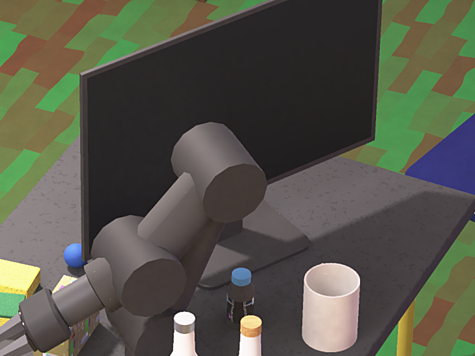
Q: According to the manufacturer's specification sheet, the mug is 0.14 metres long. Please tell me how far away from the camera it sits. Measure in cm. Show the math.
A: True span = 14.0 cm (from the question)
Edges: (329, 351), (332, 263)
Apparent span = sqrt((332 - 329)^2 + (351 - 263)^2) = 88 px
Focal length ≈ 3380 px
Distance = focal length * true span / apparent span = 3380 * 14.0 / 88 = 537.7 cm
